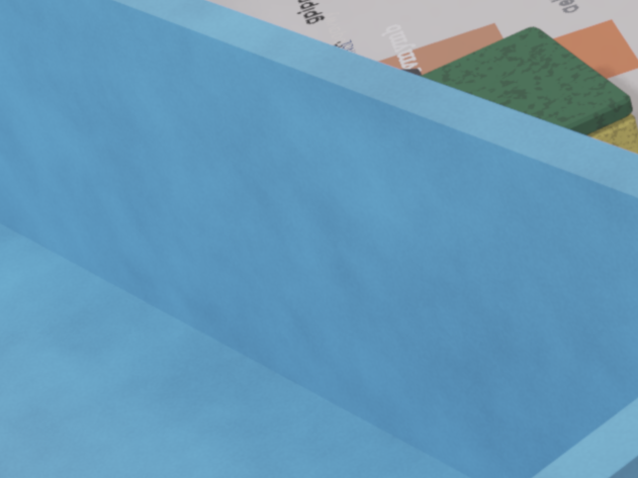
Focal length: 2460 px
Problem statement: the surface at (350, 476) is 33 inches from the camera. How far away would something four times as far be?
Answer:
132 inches.
